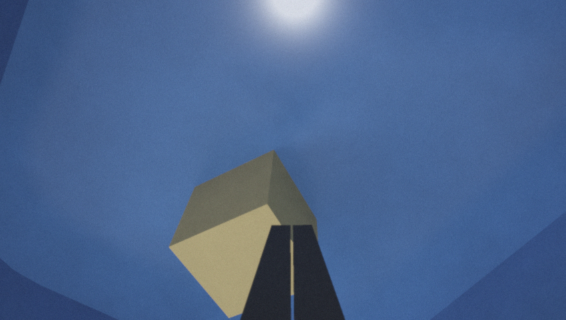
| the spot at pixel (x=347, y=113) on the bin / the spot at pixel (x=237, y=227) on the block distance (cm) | 7.1 |
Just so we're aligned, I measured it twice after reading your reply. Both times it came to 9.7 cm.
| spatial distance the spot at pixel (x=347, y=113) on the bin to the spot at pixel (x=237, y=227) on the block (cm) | 9.7 |
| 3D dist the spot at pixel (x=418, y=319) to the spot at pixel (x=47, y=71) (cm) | 32.5 |
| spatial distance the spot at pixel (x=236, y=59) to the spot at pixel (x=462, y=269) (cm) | 22.7 |
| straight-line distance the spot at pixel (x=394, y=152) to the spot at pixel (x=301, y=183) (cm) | 6.5 |
